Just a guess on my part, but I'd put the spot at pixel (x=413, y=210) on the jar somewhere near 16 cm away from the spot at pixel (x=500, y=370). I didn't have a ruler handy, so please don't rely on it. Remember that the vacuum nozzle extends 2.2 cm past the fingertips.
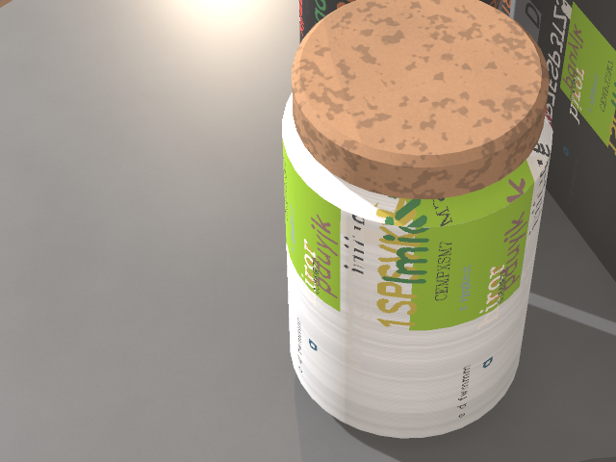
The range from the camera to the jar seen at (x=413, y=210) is 37.1 cm.
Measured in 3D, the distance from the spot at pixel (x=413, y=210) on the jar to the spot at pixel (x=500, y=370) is 8.2 cm.
